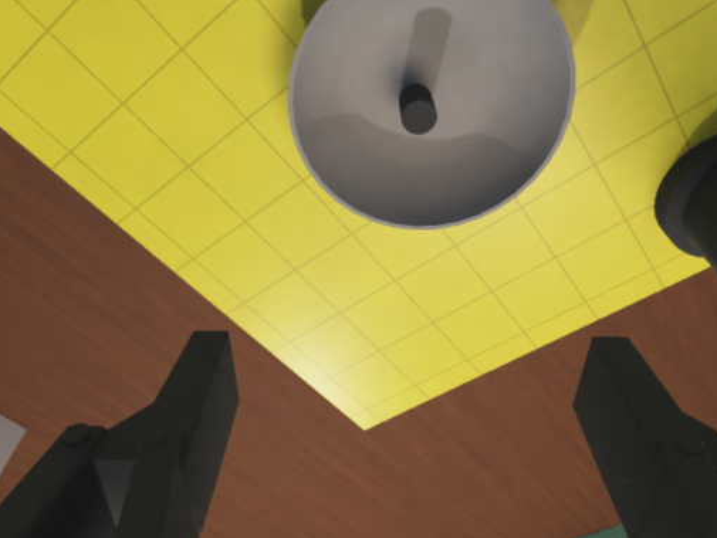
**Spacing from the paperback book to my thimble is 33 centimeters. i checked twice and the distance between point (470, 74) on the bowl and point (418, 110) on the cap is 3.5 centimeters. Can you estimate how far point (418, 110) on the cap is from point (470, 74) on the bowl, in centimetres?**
3.5 cm

